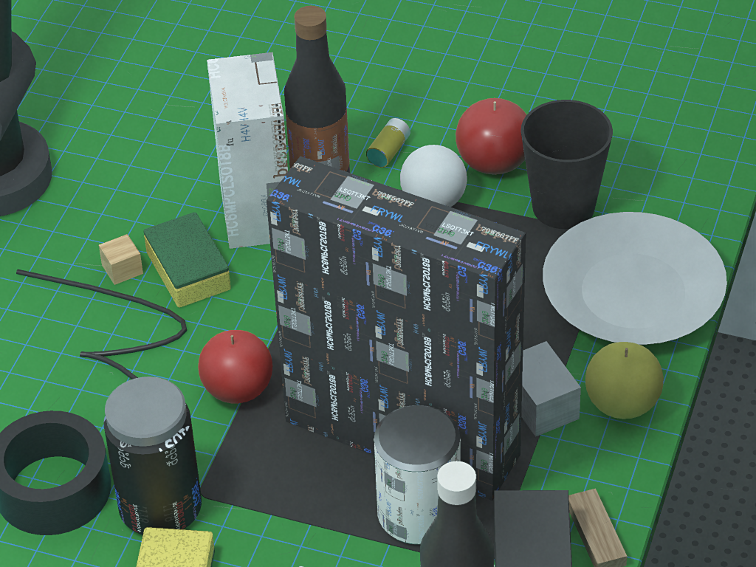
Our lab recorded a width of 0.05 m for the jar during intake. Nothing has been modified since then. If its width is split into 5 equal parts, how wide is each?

0.01 m

